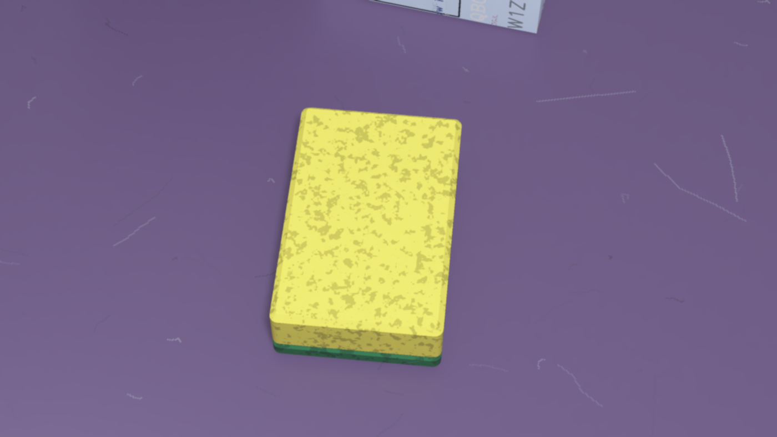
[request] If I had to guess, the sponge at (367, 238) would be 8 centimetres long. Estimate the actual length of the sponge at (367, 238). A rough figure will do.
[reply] 9 centimetres.
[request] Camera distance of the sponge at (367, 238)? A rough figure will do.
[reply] 52 centimetres.
